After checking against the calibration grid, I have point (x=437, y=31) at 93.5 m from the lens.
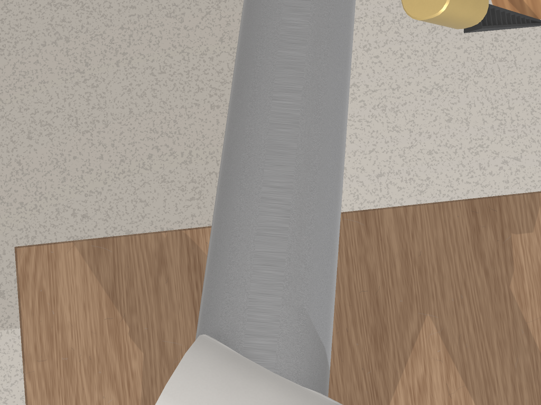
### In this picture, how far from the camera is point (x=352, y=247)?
52.6 inches.

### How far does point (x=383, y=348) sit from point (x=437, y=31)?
44.8 inches.

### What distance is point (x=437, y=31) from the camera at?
Roughly 93.5 inches. The 93.5 m figure must have the wrong number or unit.

